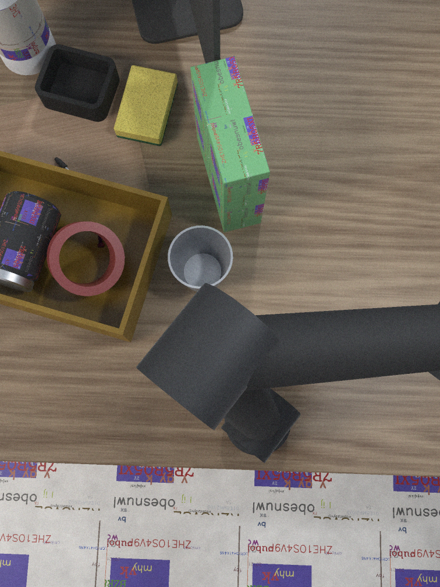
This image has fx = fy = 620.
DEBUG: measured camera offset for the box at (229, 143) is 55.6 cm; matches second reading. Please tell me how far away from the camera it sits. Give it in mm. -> 556 millimeters
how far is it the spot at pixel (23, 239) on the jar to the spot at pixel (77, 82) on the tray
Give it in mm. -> 218 millimeters
